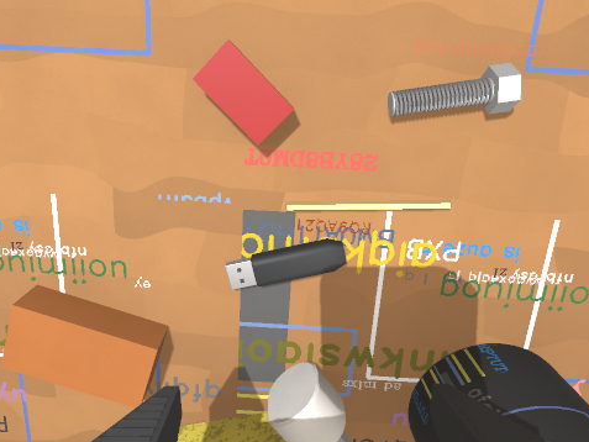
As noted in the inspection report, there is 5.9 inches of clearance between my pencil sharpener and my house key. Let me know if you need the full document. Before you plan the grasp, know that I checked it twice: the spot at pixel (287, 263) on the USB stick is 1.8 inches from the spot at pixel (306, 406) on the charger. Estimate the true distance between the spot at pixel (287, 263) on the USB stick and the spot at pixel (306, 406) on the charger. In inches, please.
1.8

